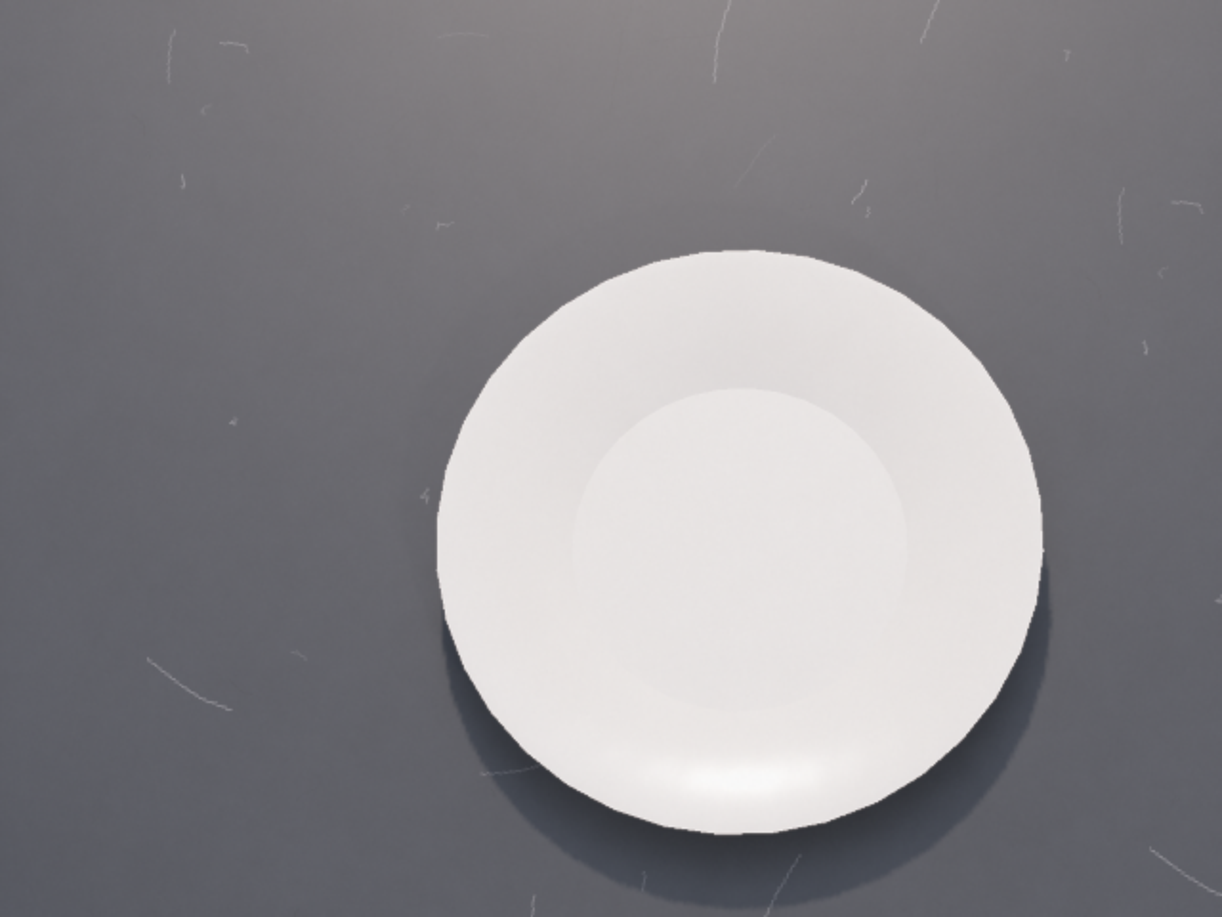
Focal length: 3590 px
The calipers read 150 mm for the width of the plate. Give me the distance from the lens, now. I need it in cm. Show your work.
Actual size ~ 15.0 cm (your figure)
Endpoints: (438, 542), (1041, 542)
Size in pixels = 1041 - 438 = 603 px
Depth = focal length * actual size / size in pixels = 3590 * 15.0 / 603 = 89.3 cm
